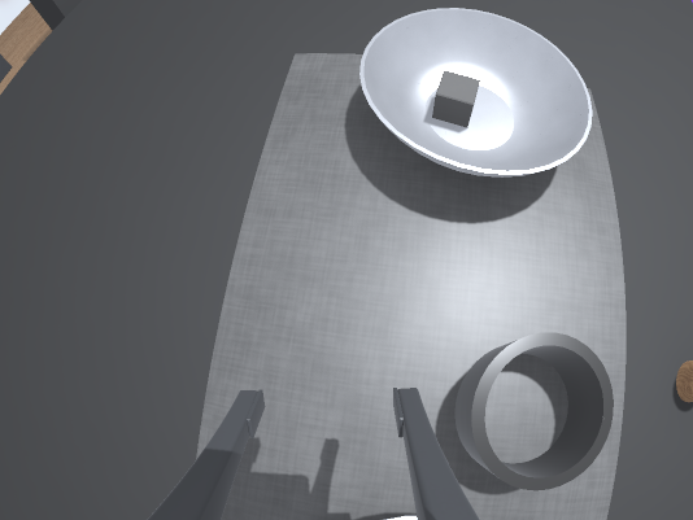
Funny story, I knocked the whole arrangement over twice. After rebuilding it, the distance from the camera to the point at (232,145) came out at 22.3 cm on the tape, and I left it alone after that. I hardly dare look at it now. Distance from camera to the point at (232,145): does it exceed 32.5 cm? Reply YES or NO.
NO.

